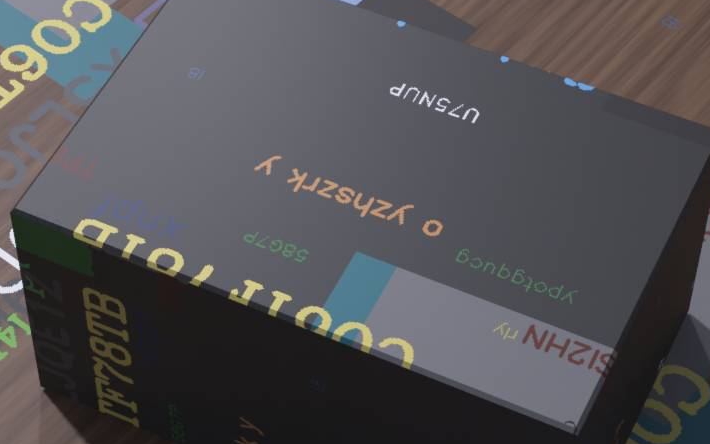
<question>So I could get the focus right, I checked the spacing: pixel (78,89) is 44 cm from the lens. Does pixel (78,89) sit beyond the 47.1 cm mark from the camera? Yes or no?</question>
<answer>no</answer>
